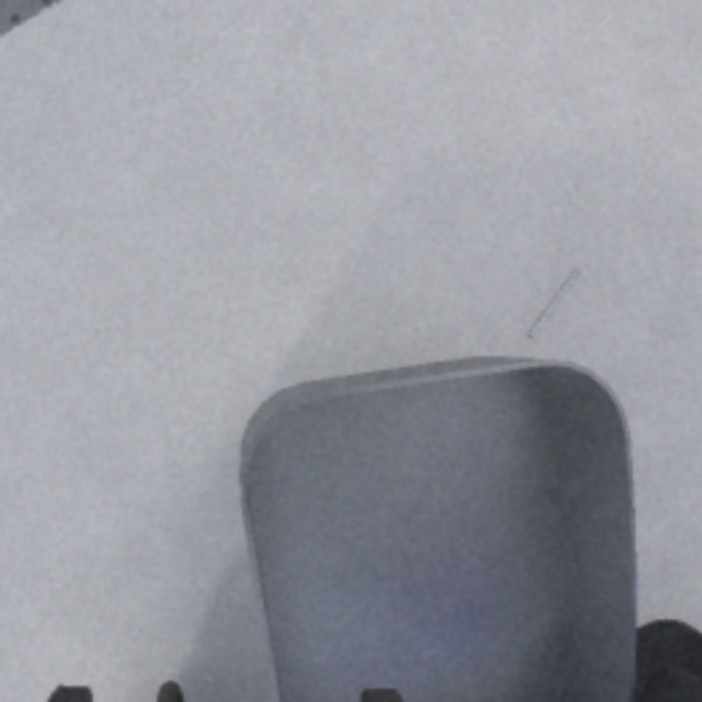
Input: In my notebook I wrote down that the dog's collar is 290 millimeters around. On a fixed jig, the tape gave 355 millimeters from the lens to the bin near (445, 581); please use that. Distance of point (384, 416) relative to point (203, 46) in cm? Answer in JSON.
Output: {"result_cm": 19.6}
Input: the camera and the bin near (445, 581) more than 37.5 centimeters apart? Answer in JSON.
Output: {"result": false}
